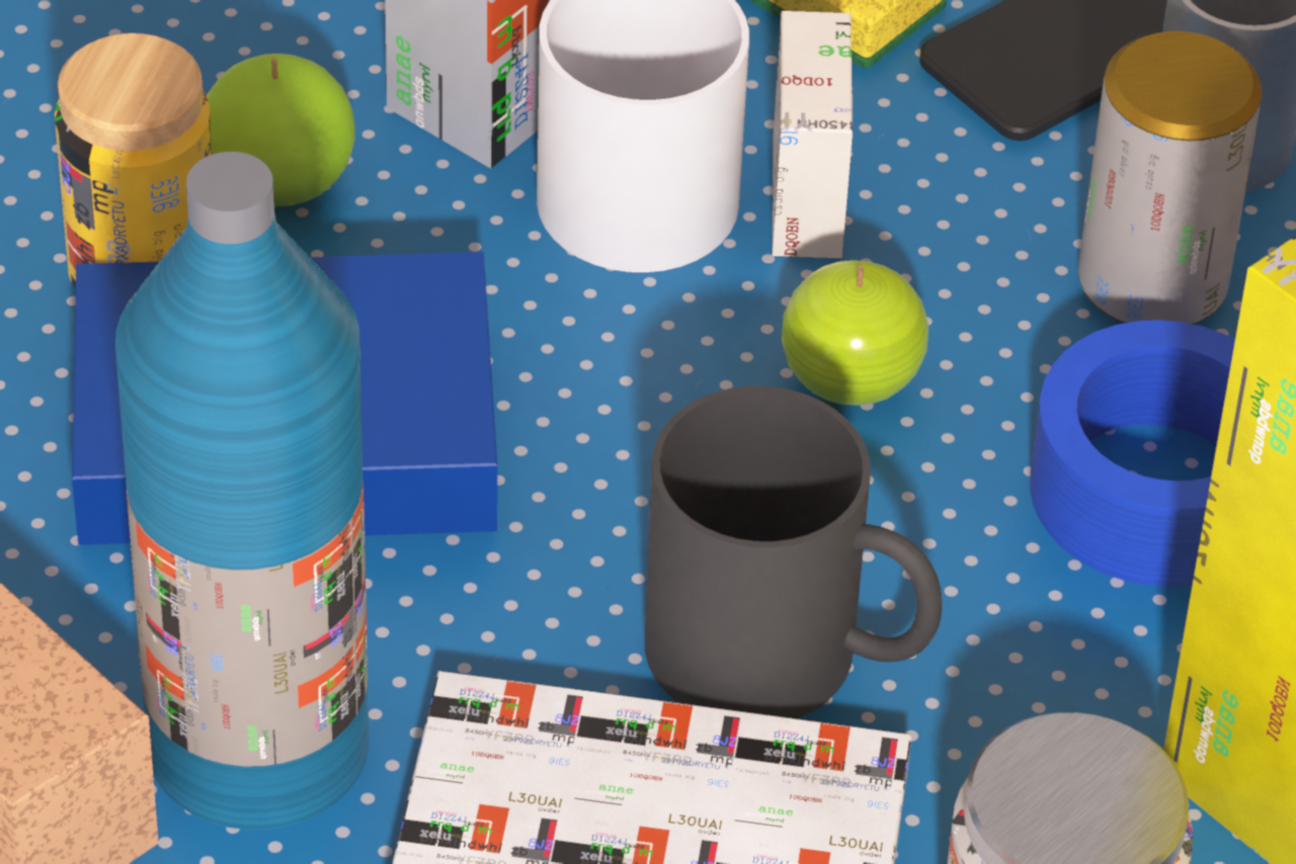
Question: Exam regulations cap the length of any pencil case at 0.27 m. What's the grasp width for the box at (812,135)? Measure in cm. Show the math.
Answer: Distance from the camera ≈ 199.2 cm
Opposite edges: (773, 133), (850, 136)
Apparent size = √((850 − 773)² + (136 − 133)²) = 77 px
Focal length ≈ 4660 px
Actual size = distance from the camera × apparent size / focal length = 199.2 × 77 / 4660 = 3.3 cm
